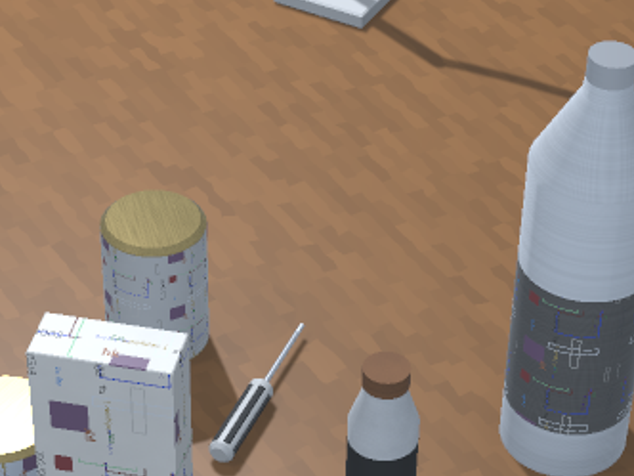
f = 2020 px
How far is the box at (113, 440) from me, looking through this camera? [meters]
1.2
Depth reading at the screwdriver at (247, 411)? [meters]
1.4
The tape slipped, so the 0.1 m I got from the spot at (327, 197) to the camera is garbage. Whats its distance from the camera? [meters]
1.6
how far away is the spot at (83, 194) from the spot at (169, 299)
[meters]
0.2
